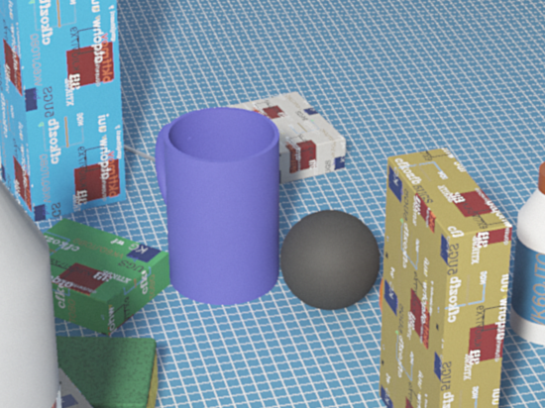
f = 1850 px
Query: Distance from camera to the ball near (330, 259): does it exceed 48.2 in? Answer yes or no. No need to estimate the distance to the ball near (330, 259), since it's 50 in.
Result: Yes.
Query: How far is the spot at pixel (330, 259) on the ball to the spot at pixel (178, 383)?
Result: About 5.3 in.
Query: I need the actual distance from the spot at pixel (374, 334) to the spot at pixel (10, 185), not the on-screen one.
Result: About 13.4 in.
